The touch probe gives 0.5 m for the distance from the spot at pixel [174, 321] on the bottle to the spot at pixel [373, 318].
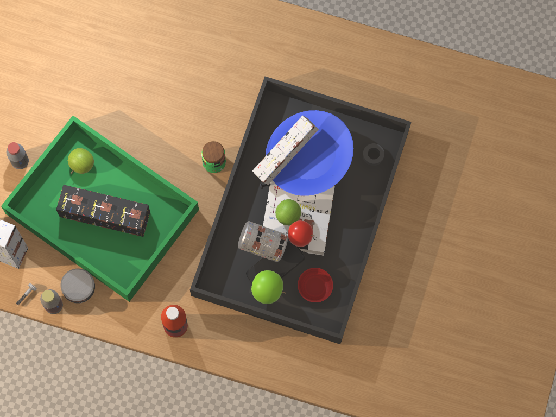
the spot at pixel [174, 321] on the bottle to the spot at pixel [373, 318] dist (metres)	0.5
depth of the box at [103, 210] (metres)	3.8
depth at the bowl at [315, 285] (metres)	3.8
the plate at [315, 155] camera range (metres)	3.8
